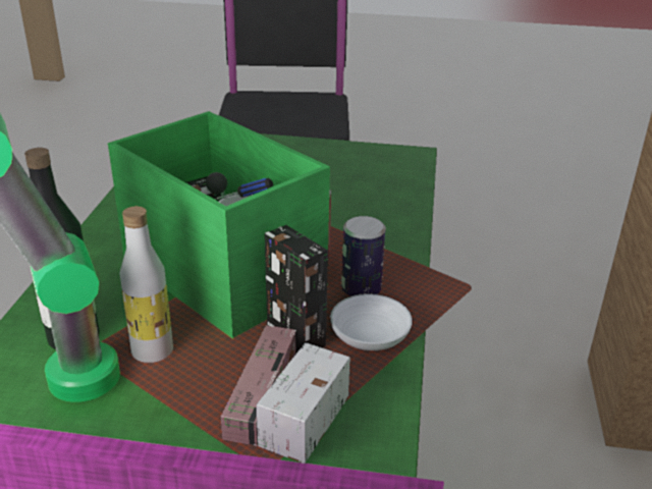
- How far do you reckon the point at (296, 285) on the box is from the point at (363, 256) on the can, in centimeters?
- About 16.5 cm.
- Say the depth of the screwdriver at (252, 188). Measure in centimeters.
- About 114.3 cm.
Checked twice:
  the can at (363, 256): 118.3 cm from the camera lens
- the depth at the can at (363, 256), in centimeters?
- 118.3 cm.
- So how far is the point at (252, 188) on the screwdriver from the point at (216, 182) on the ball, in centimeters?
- About 11.2 cm.
